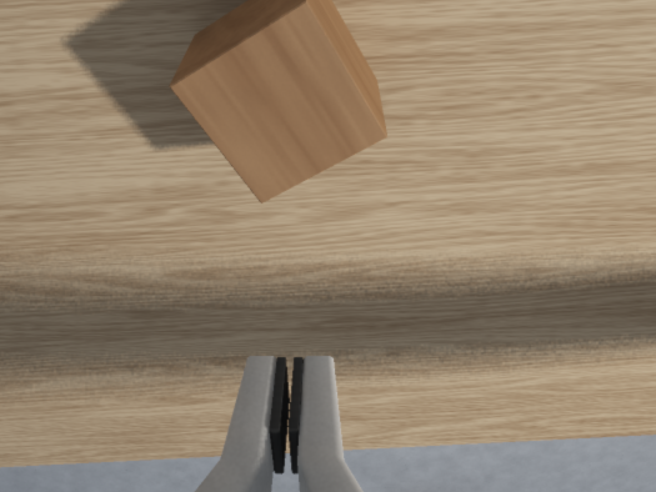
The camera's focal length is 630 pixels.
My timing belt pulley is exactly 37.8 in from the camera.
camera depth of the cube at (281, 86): 8.2 in.
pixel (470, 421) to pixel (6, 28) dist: 12.8 in.
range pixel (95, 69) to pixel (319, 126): 4.2 in.
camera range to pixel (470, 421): 15.5 in.
